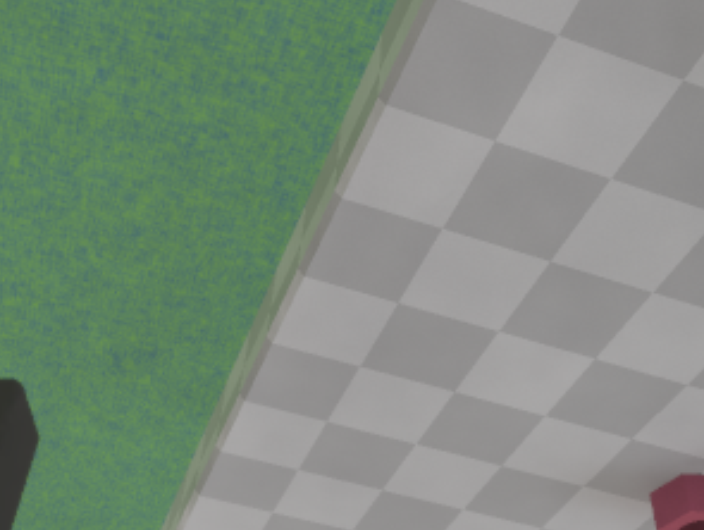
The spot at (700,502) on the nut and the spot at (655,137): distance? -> Close to 14 cm.
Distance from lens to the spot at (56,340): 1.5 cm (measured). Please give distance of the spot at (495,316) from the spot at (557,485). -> About 8.7 cm, straight-line.
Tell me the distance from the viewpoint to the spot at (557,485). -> It's about 31.7 cm away.
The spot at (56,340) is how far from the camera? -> About 169.4 cm, going by the photo. Is 1.5 cm a typo?
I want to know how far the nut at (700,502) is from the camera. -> Looks like 30 cm.
